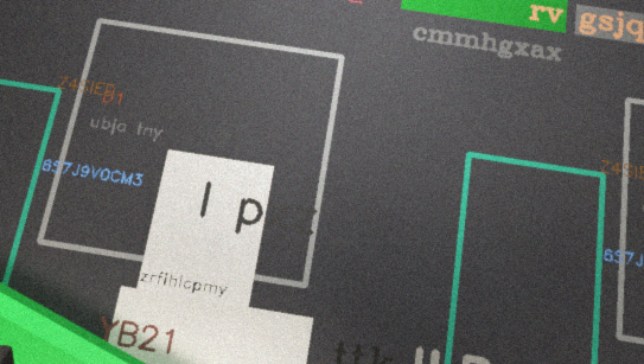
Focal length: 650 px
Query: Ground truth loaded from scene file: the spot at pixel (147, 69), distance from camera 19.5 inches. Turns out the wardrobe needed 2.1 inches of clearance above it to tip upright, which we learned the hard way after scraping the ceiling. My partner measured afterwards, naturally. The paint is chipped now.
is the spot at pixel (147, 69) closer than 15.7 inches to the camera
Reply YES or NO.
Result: NO
